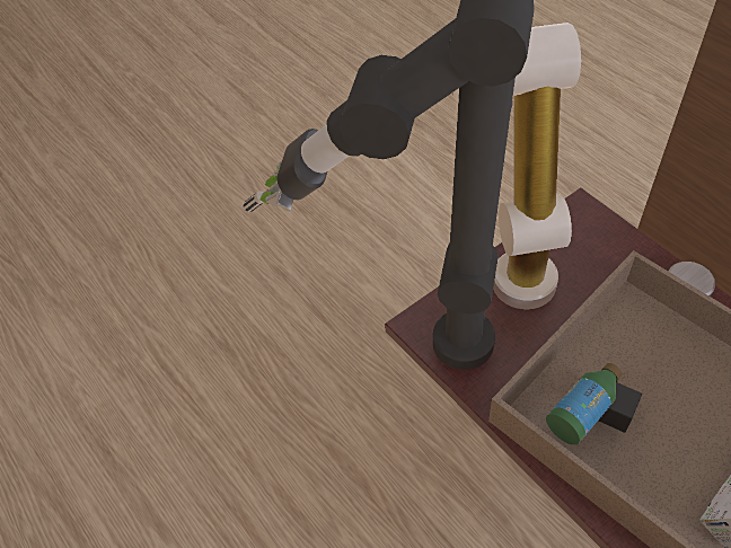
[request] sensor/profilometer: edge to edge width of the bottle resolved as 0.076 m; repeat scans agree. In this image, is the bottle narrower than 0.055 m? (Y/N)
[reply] N
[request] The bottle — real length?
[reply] Along its longest axis, the bottle measures 0.185 m.
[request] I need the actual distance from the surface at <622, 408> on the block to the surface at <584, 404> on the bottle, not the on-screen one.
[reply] A string stretched from the surface at <622, 408> on the block to the surface at <584, 404> on the bottle would measure 0.119 m.
